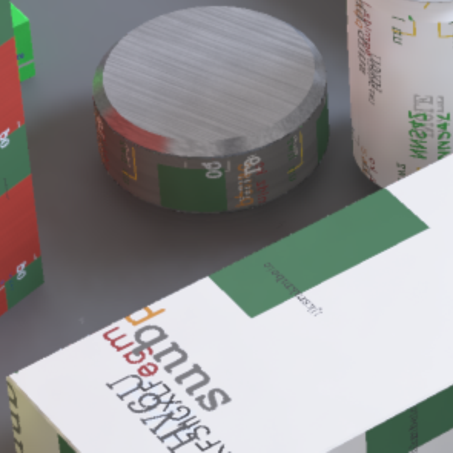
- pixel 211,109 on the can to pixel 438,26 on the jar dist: 0.3 feet
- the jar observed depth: 4 feet
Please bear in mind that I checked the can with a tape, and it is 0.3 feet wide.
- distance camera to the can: 4.5 feet
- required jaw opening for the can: 0.3 feet
